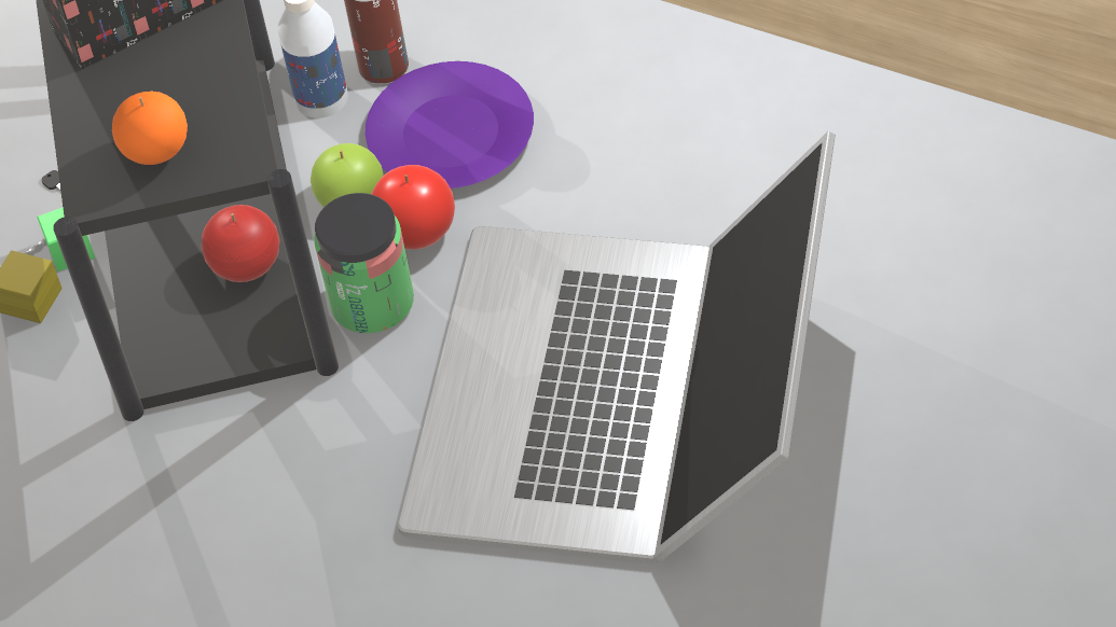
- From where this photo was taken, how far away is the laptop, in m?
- About 2.44 m.
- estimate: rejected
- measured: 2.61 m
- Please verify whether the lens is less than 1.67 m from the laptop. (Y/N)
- N.
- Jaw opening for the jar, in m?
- 0.09 m wide.
